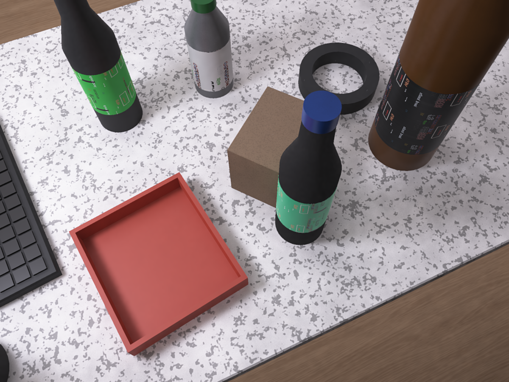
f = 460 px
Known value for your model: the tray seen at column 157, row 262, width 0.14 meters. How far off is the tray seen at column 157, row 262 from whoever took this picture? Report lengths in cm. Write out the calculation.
Real size ≈ 14.0 cm (from the question)
Edge pixels: (99, 294), (212, 224)
Apparent size = √((212 − 99)² + (294 − 224)²) = 133 px
Depth = focal length × real size / apparent size = 460 × 14.0 / 133 = 48.4 cm
